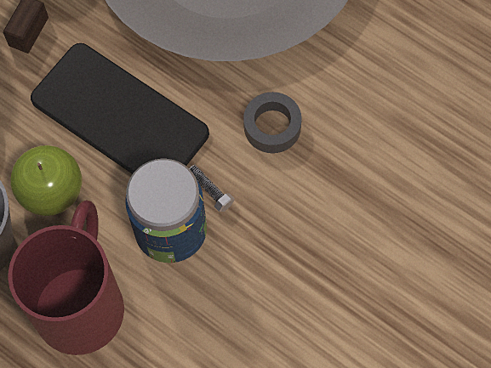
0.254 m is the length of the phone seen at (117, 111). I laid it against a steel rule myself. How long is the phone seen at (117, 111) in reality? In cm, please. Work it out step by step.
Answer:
Actual size = 25.4 cm (your figure)
Answer: 25.4 cm
